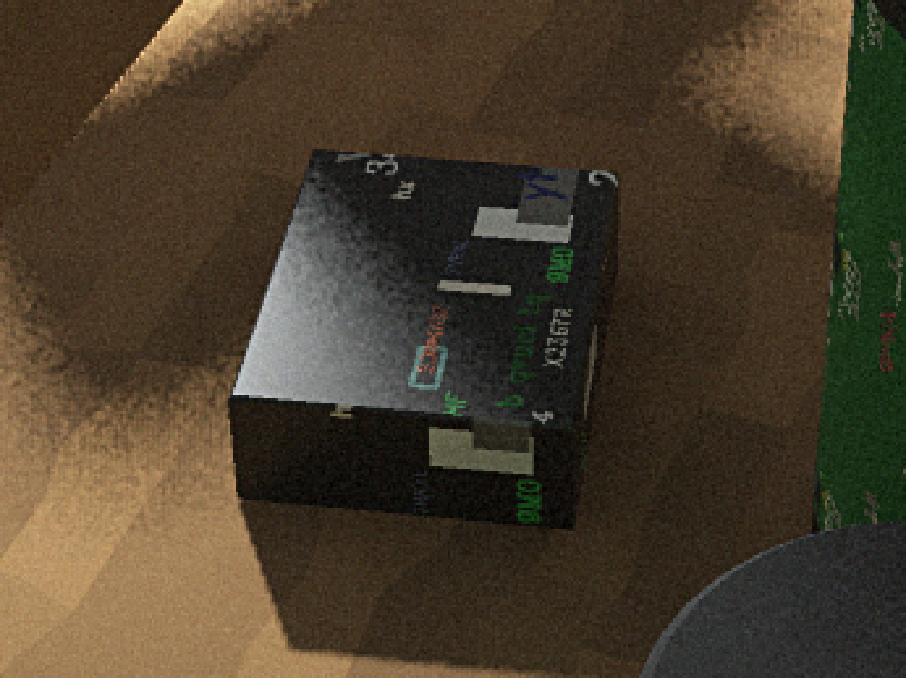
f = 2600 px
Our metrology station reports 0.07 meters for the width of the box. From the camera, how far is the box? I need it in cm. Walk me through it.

True span ≈ 7.0 cm (from the question)
Endpoints: (254, 319), (604, 352)
Apparent span = √((604 - 254)² + (352 - 319)²) = 352 px
Depth = focal length × true span / apparent span = 2600 × 7.0 / 352 = 51.7 cm
